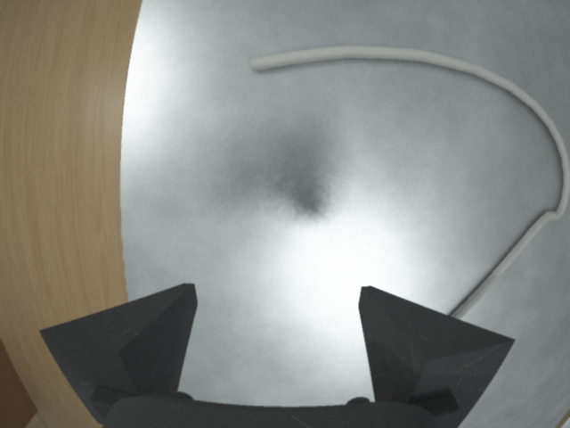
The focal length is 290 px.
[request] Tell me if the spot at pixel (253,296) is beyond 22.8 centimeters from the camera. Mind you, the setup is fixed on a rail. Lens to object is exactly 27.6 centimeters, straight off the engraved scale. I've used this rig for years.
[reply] Yes.
